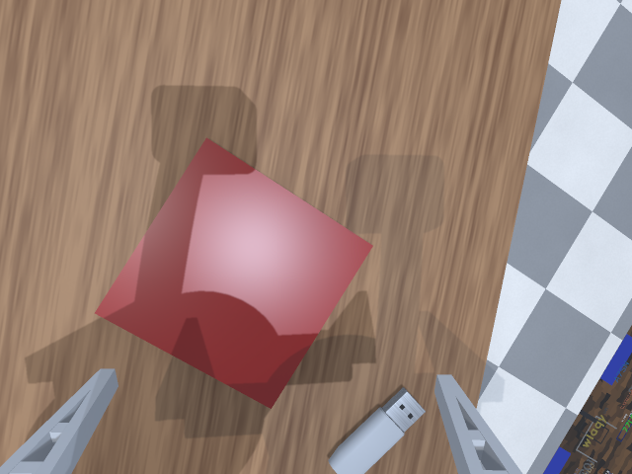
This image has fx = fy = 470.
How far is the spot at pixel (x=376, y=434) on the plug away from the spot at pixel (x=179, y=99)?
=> 145 mm
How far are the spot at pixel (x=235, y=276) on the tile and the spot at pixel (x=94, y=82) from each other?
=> 83 mm
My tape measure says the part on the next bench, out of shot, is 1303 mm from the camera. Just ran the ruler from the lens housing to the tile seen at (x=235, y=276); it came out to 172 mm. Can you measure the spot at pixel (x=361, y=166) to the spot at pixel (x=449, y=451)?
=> 124 mm
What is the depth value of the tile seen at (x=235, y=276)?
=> 172 mm
